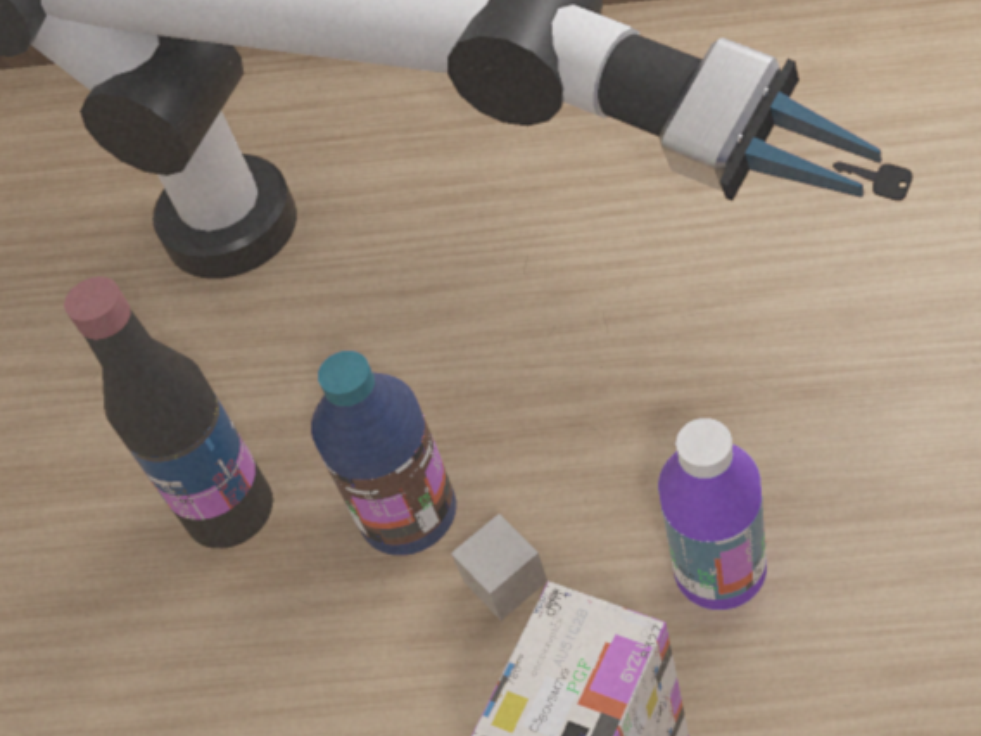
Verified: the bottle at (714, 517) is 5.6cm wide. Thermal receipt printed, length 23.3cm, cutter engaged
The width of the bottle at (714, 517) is 5.6cm.
